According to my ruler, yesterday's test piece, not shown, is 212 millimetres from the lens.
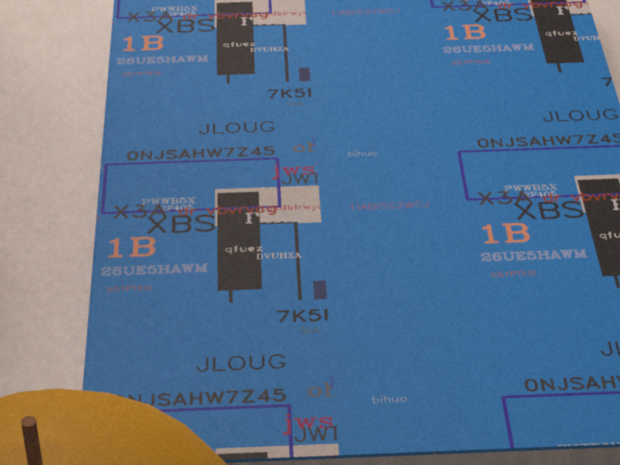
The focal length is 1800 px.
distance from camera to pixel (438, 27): 516 millimetres
